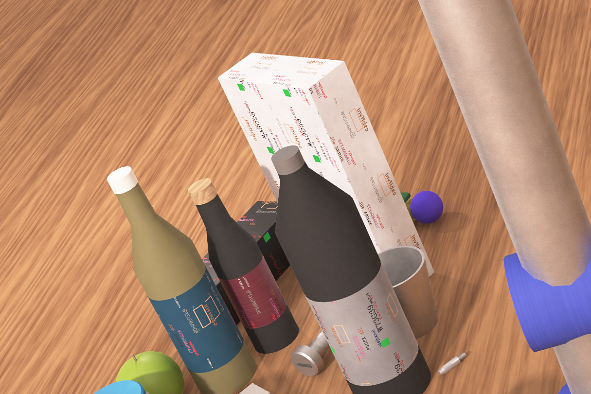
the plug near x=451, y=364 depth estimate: 1.47 m
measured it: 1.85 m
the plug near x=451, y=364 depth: 1.85 m
